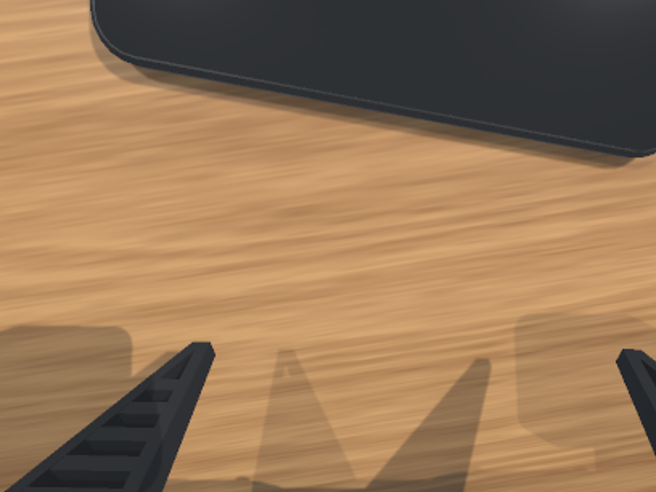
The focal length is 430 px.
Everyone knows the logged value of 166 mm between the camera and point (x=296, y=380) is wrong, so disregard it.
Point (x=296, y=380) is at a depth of 143 mm.
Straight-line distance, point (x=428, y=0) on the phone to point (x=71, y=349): 146 mm.
